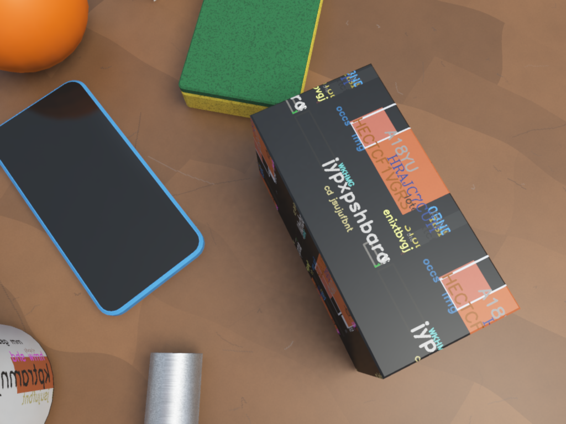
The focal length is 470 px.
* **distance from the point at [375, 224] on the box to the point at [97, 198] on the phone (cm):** 16.8
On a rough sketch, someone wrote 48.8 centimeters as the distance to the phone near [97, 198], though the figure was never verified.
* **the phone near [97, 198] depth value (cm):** 27.7
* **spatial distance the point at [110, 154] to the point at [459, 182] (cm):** 21.1
